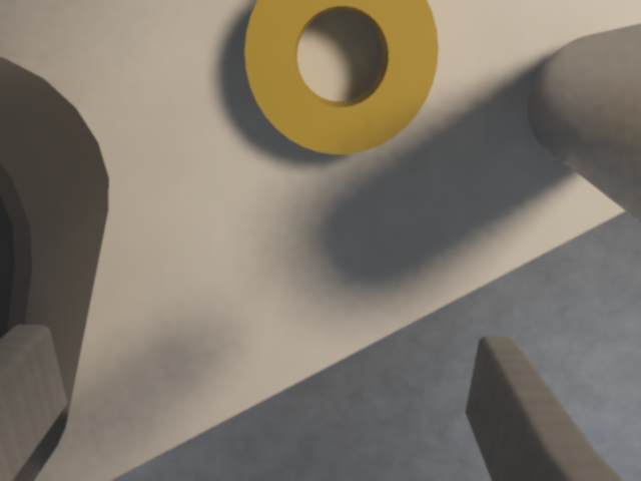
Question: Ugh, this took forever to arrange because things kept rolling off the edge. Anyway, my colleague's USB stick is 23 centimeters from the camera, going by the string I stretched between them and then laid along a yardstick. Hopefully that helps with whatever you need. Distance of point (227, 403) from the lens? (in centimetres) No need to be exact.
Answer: 24

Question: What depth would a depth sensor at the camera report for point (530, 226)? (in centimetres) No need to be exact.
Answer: 20

